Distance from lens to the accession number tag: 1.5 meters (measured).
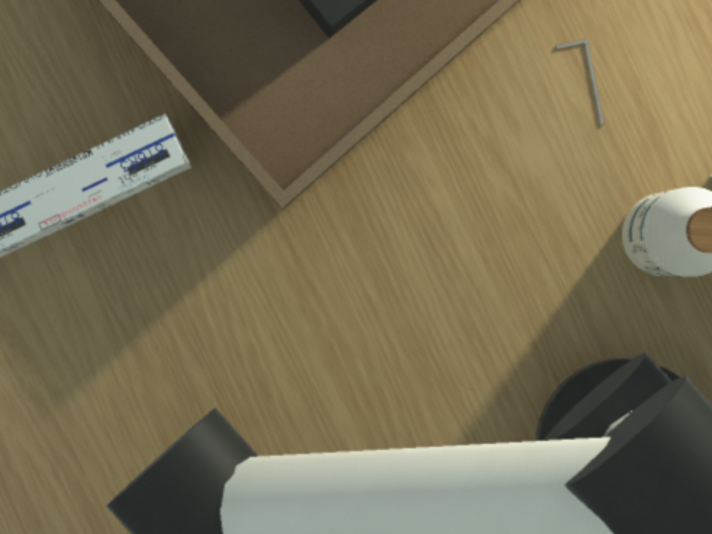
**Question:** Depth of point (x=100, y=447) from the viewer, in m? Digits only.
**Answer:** 1.95

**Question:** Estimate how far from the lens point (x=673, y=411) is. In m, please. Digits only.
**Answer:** 1.56

